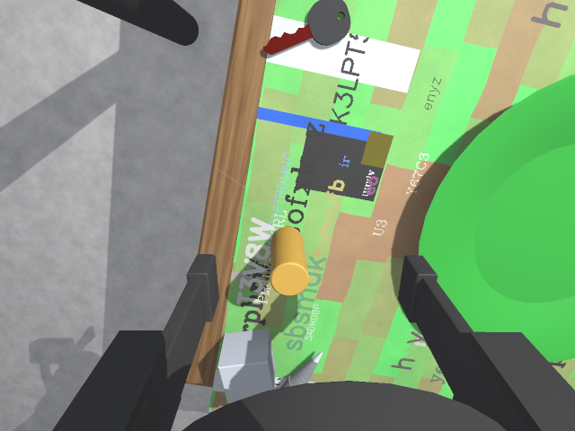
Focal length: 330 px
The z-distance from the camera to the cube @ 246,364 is 9 inches.
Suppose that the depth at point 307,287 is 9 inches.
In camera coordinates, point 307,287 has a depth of 9 inches.
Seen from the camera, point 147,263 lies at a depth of 47 inches.
